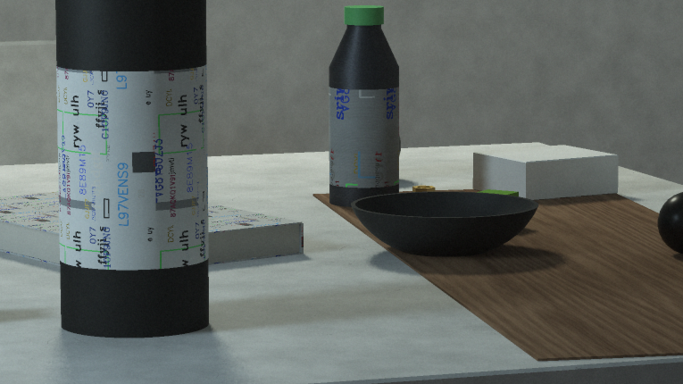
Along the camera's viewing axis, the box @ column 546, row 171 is 2.22 m out.
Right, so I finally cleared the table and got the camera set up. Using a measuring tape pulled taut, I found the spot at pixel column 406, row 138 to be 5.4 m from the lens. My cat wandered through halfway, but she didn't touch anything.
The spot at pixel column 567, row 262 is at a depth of 1.93 m.
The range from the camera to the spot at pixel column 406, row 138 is 5.4 m.
